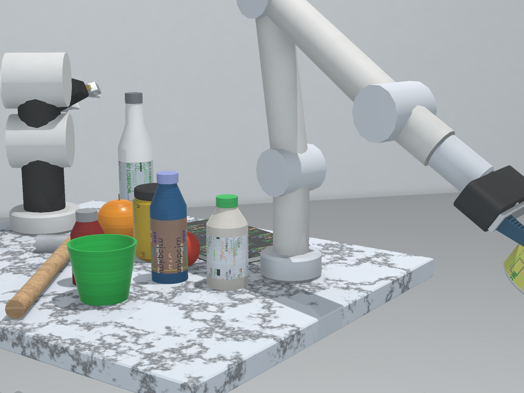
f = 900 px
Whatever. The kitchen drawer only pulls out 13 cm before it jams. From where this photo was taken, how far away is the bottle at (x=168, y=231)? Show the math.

Real span ~ 5.0 cm
Edge pixels: (150, 228), (187, 227)
Span in pixels = sqrt((187 - 150)**2 + (228 - 227)**2) = 37 px
Depth = focal length * real span / span in pixels = 900 * 5.0 / 37 = 121.6 cm
